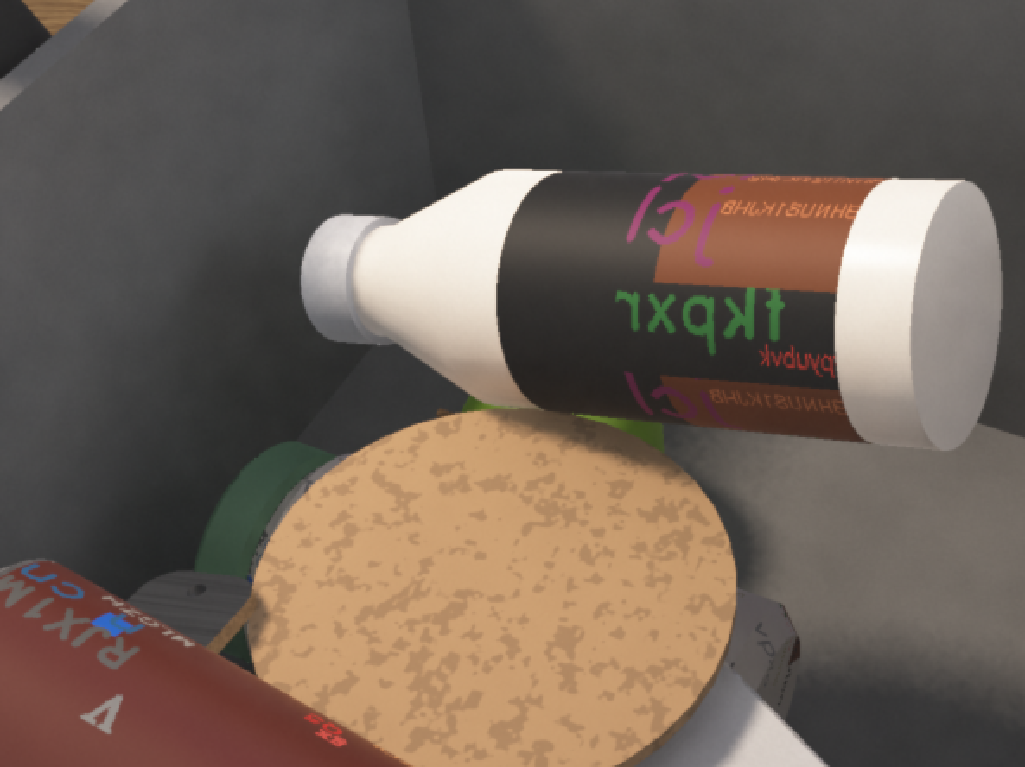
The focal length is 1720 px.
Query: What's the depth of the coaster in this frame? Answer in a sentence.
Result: I'd say 344 mm.
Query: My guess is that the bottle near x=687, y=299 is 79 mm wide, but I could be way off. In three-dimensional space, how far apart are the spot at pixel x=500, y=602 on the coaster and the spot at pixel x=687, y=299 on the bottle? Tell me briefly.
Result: roughly 71 mm
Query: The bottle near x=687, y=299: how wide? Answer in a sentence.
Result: It measures about 51 mm.
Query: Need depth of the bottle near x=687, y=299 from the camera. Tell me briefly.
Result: Estimated at 336 mm.
